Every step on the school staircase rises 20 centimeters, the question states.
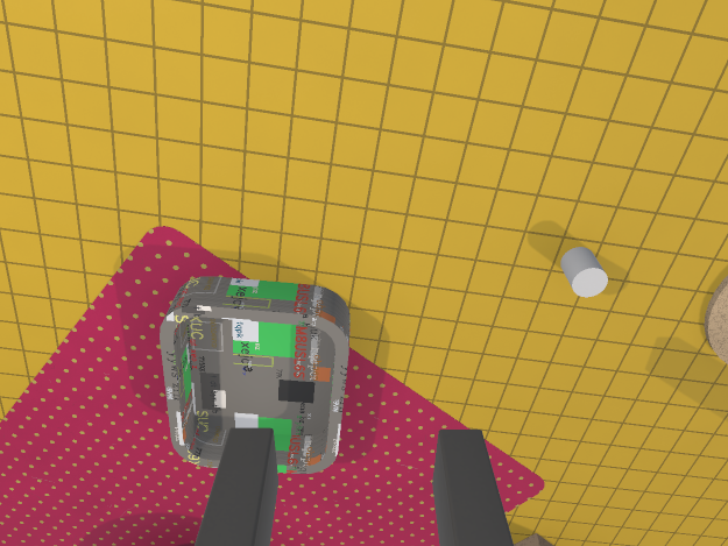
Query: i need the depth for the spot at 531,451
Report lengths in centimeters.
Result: It's 35.7 centimeters away.
